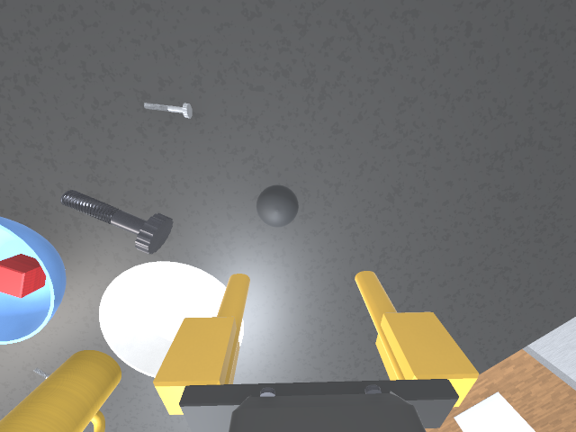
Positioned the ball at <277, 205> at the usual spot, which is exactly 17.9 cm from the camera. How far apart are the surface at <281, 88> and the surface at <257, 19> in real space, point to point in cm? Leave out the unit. 5.6
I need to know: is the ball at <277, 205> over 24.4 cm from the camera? No.
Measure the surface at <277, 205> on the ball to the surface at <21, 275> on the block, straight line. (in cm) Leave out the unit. 25.7
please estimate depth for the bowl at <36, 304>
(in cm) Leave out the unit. 22.7
